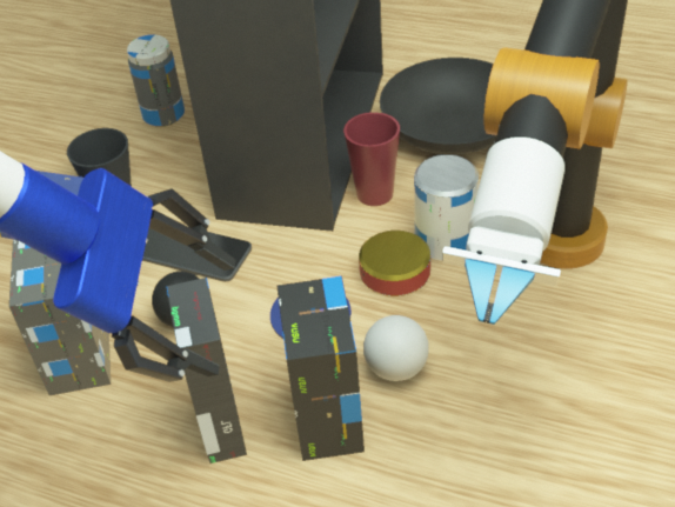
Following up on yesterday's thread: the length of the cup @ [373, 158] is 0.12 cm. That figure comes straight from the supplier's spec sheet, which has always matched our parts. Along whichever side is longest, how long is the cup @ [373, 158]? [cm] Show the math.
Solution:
0.12 cm can't be right, so I'll go by the picture.
Distance from the camera ≈ 124.5 cm
Edge pixels: (371, 113), (371, 205)
Span in pixels = 205 - 113 = 92 px
Focal length ≈ 980 px
True span = distance from the camera · span in pixels / focal length = 124.5 · 92 / 980 = 11.7 cm
